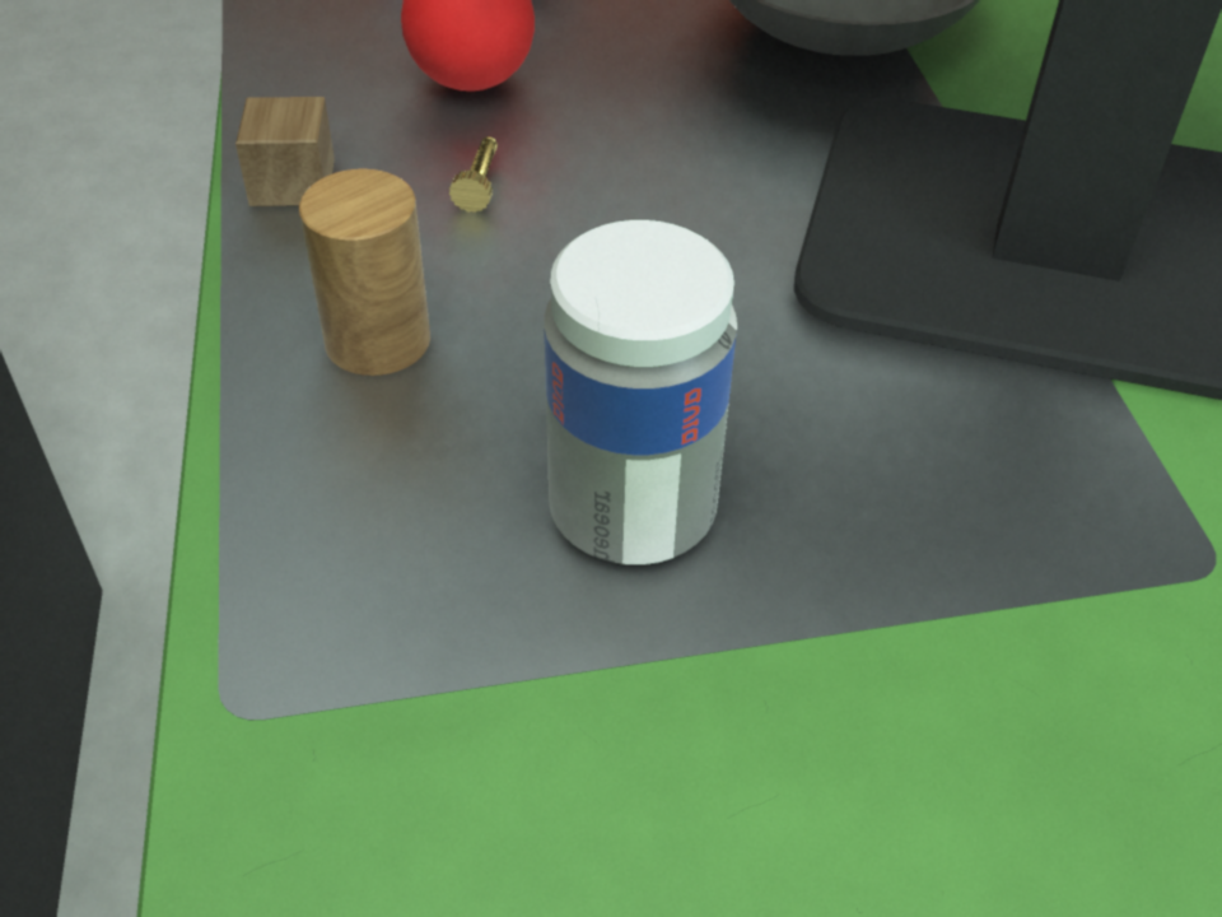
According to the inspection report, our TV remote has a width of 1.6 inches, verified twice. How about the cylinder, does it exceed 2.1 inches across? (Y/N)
N
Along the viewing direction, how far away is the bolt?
24.7 inches
